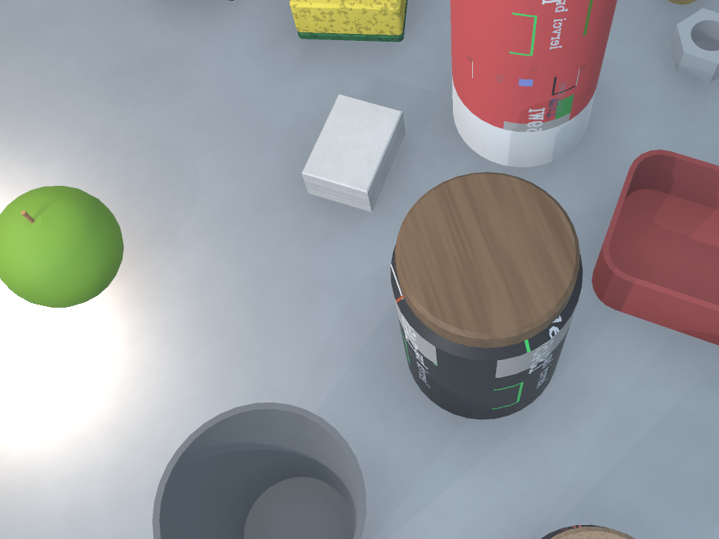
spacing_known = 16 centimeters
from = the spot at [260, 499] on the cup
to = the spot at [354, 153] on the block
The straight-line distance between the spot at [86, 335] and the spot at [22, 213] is 6.7 centimeters.
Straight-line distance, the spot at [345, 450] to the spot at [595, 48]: 19 centimeters.
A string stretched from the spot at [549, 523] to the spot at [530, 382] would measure 6.5 centimeters.
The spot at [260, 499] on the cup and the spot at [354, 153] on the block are 16 centimeters apart.
